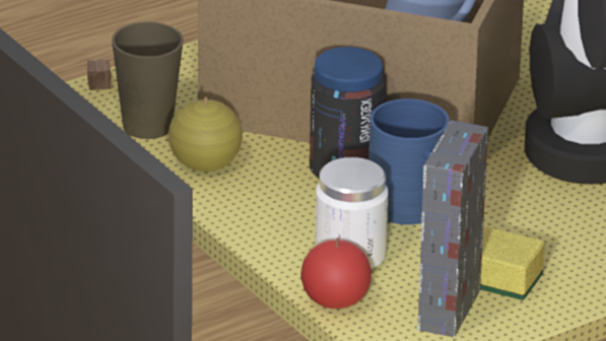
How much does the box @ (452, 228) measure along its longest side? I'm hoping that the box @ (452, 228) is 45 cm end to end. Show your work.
Distance ~ 420.4 cm
Edge pixels: (447, 335), (457, 122)
Span in pixels = sqrt((457 - 447)**2 + (335 - 122)**2) = 213 px
Focal length ~ 4310 px
Real span = distance * span in pixels / focal length = 420.4 * 213 / 4310 = 20.8 cm
